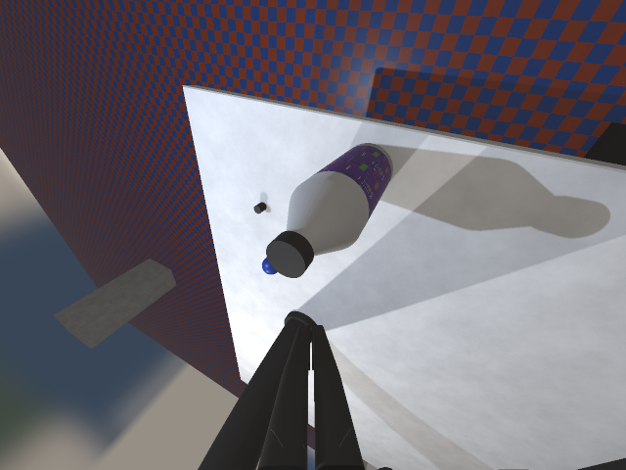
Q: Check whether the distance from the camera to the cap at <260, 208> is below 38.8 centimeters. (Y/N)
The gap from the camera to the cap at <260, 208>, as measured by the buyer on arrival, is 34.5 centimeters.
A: Y
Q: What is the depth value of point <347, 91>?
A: 73.5 centimeters from the camera.
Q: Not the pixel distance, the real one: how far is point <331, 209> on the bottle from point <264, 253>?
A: I get 29.9 centimeters.
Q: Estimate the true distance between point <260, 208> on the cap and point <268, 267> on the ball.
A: 10.4 centimeters
